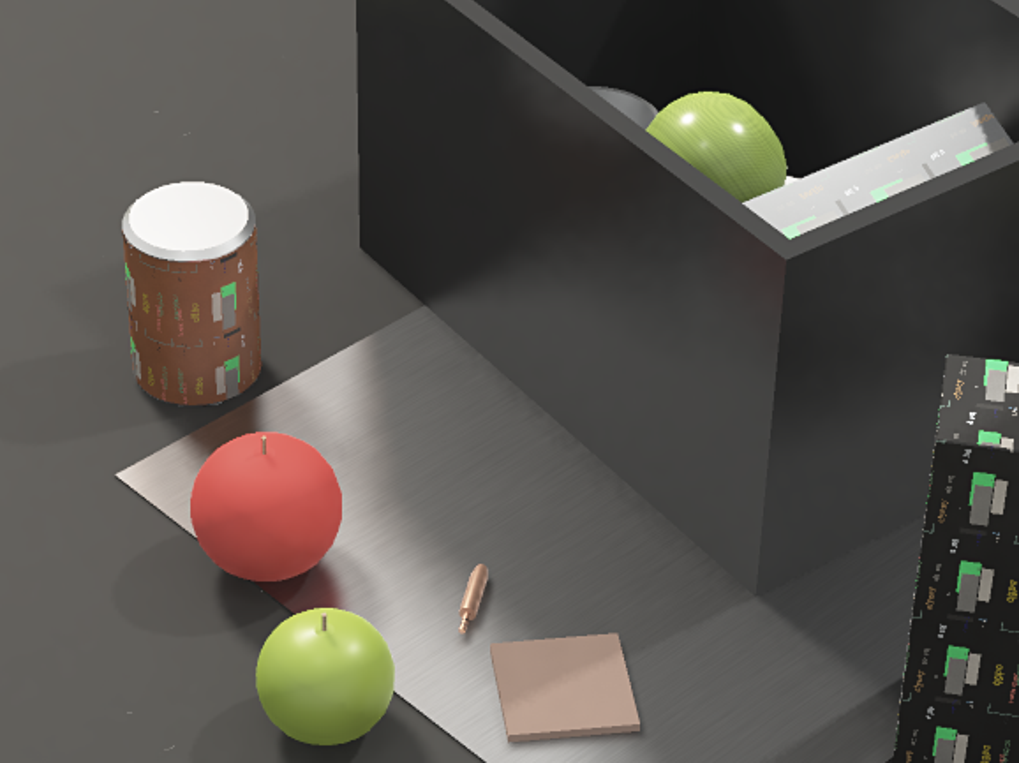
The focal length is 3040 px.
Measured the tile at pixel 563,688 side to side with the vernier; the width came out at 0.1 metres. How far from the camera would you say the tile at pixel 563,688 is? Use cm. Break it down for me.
Actual size ~ 10.0 cm (your figure)
Endpoints: (499, 693), (627, 681)
Apparent size = sqrt((627 - 499)**2 + (693 - 681)**2) = 129 px
Depth = focal length * actual size / apparent size = 3040 * 10.0 / 129 = 235.7 cm
